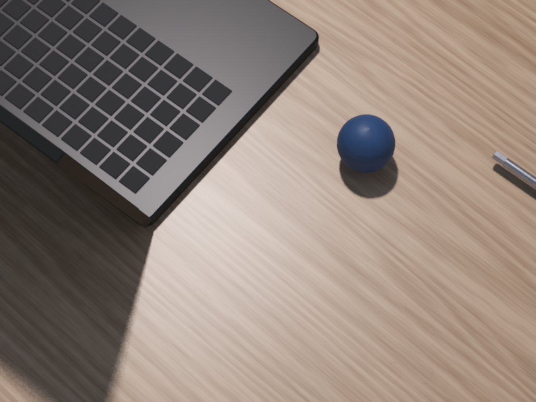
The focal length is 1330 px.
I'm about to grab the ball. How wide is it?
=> roughly 4.2 cm
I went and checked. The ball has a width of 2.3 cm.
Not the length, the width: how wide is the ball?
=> 2.3 cm wide.
